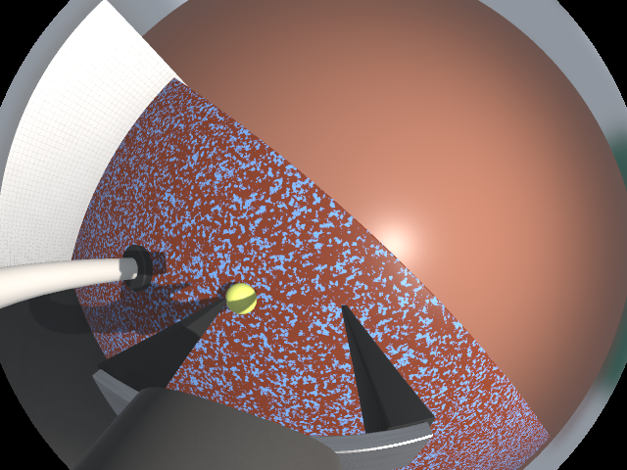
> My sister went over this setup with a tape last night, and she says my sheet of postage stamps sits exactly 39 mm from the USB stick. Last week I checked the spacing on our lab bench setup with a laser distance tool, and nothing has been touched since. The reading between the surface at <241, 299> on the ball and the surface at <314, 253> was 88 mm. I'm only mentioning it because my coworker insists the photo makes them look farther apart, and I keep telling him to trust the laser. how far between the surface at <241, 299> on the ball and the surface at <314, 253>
88 mm.
